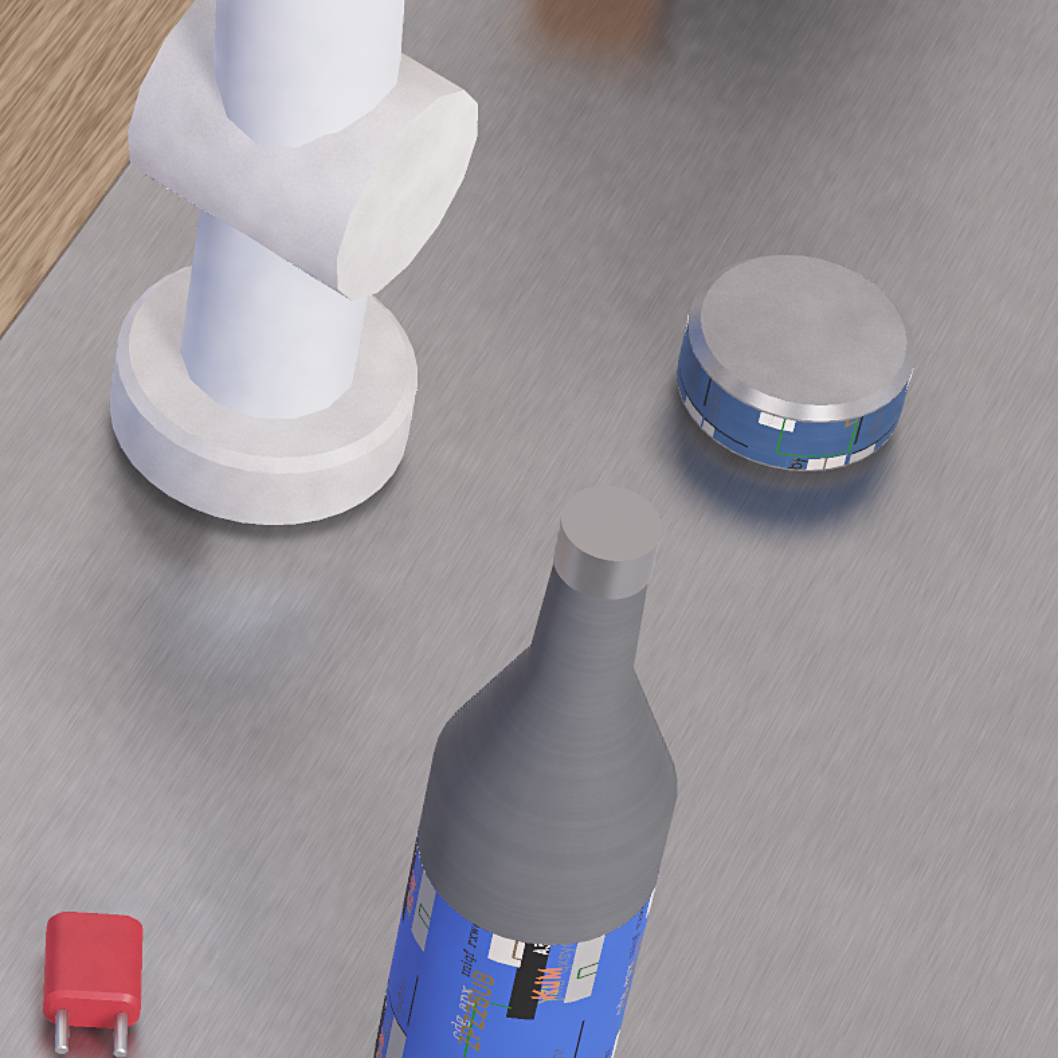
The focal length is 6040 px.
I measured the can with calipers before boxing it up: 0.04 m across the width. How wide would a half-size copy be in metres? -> 0.02 m
